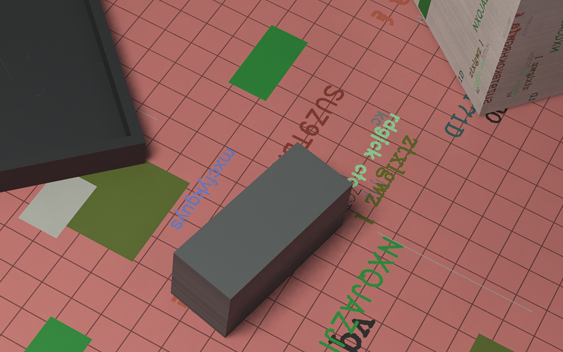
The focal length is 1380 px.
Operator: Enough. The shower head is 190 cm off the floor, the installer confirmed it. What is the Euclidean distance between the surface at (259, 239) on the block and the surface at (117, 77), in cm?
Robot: 9.2 cm
